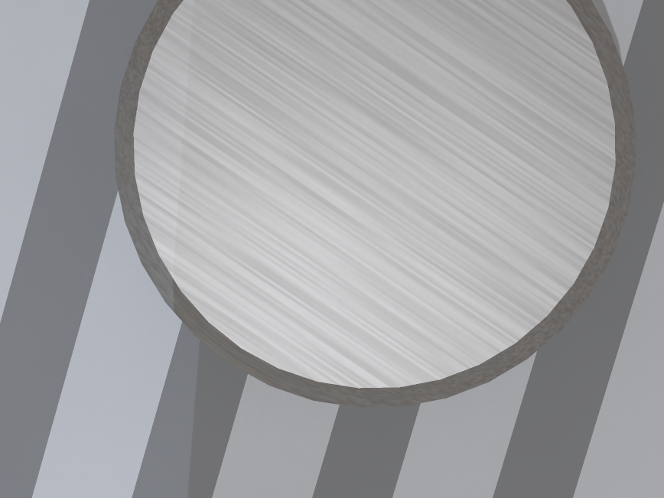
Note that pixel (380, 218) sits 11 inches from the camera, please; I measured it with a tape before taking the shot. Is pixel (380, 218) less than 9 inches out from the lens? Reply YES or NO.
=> NO
